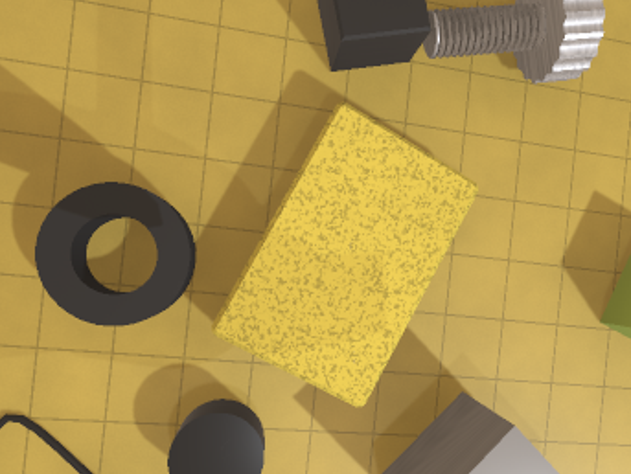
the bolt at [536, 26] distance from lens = 0.231 metres
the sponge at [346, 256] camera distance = 0.226 metres
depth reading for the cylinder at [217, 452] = 0.22 metres
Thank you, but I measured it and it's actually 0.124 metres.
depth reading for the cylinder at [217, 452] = 0.124 metres
